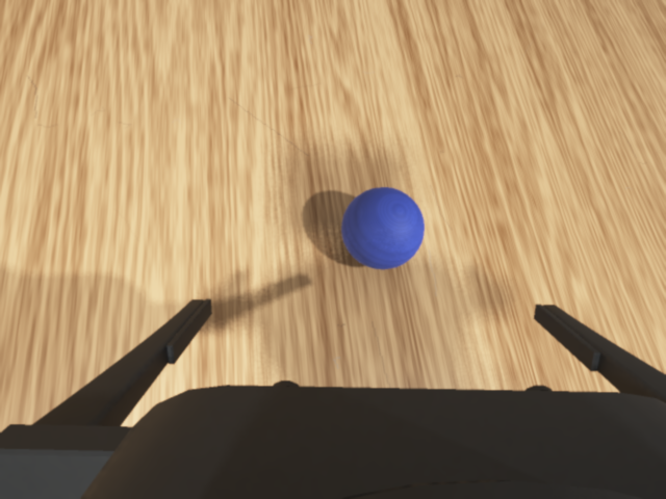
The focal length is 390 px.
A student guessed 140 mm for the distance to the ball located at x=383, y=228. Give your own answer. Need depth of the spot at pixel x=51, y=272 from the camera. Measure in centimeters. 16.3
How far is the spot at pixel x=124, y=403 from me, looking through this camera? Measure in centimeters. 7.4
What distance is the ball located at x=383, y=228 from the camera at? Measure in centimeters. 17.1
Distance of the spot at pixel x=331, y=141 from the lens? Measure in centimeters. 22.7
